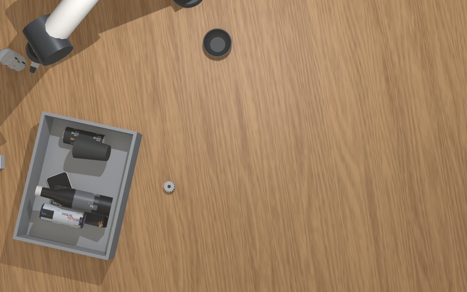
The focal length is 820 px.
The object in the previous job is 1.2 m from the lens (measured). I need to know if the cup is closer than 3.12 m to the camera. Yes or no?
Yes.

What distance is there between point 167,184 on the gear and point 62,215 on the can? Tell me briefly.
Looks like 0.34 m.

